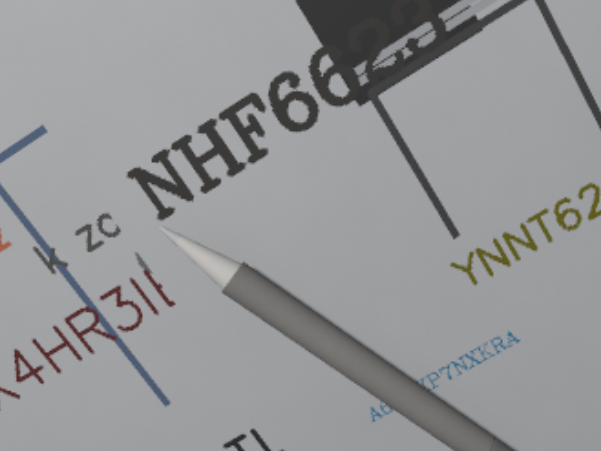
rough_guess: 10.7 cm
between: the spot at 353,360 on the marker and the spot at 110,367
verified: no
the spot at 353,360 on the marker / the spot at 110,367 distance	7.8 cm
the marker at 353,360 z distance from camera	21.7 cm
